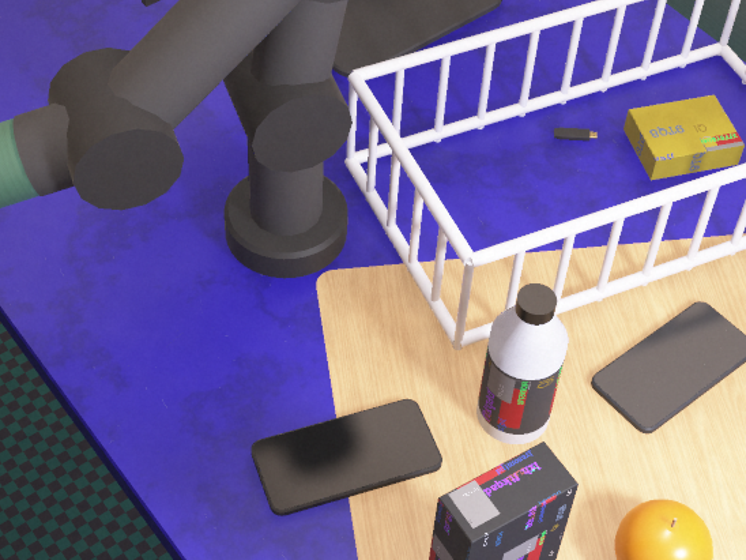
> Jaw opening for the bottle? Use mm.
About 58 mm
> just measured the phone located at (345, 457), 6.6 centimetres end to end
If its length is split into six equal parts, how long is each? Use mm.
11 mm
